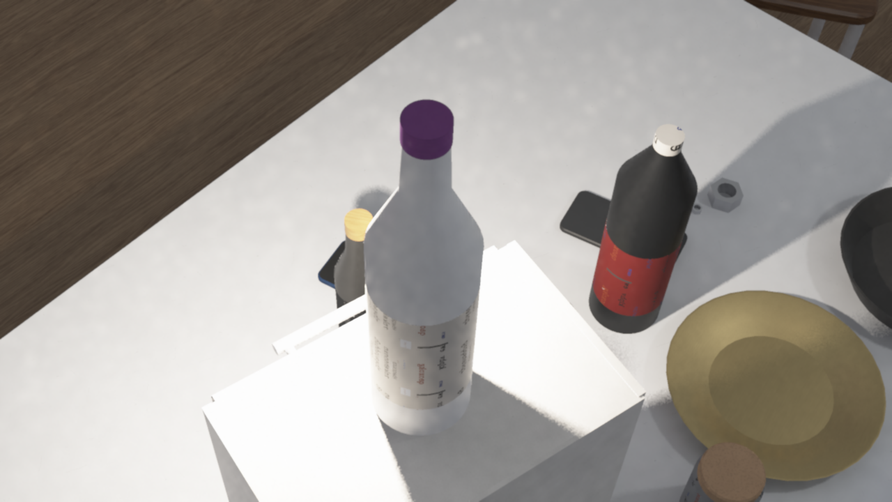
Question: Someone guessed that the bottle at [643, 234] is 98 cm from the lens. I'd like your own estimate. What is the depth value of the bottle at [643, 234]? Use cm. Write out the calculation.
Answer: Actual span ≈ 8.5 cm
Edge pixels: (606, 217), (681, 239)
Apparent span = √((681 − 606)² + (239 − 217)²) = 78 px
Focal length ≈ 1170 px
Distance from the camera = focal length × actual span ÷ apparent span = 1170 × 8.5 ÷ 78 = 127.5 cm
